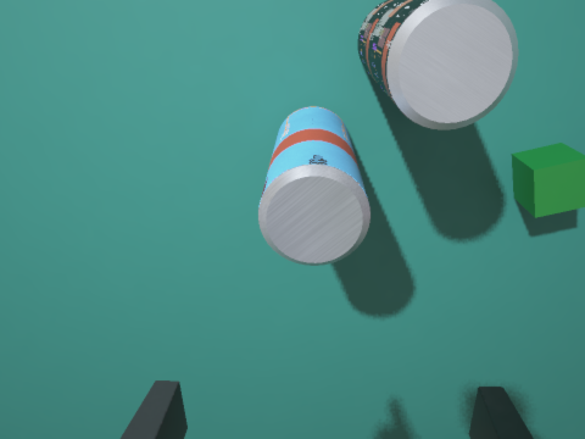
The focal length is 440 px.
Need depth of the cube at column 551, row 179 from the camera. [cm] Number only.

29

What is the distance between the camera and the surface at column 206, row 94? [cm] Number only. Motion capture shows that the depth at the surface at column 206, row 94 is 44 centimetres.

44

